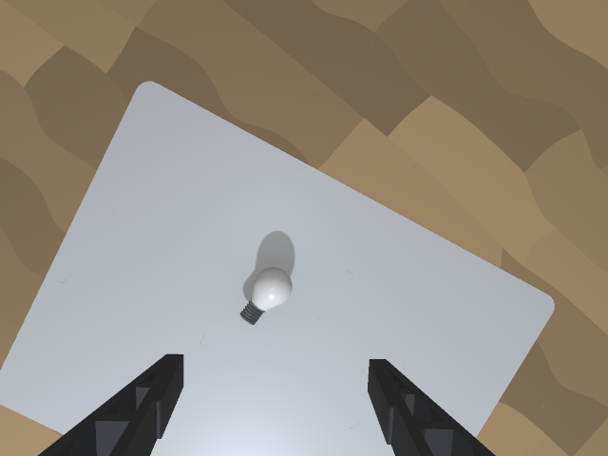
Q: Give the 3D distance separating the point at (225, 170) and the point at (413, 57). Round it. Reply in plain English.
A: As the crow flies, the point at (225, 170) to the point at (413, 57) is 6 inches.
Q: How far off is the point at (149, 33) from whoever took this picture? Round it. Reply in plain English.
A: The camera is separated from the point at (149, 33) by 12 inches.
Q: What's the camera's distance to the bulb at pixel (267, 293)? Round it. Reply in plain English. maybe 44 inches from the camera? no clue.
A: The bulb at pixel (267, 293) has a depth from the camera of 12 inches.
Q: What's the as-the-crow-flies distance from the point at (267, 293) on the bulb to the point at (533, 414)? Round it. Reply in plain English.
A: The direct distance between the point at (267, 293) on the bulb and the point at (533, 414) works out to 9 inches.
